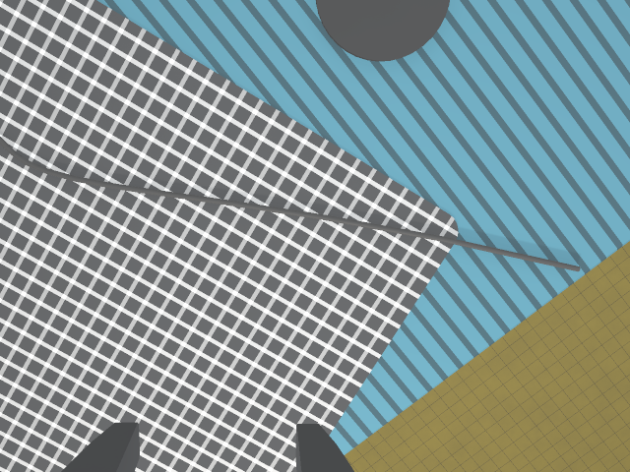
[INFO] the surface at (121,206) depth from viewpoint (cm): 37
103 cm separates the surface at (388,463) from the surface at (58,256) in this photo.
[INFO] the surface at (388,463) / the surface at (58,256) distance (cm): 103
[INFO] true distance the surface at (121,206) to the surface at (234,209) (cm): 8
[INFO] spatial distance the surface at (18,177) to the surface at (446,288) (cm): 30
